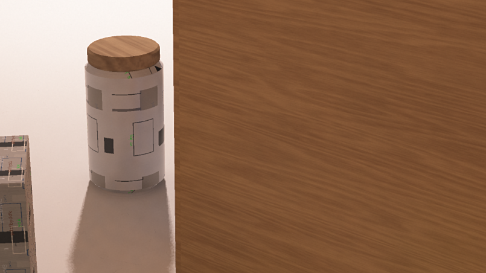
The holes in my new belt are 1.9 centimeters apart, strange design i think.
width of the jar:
7.5 centimeters
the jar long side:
15.4 centimeters
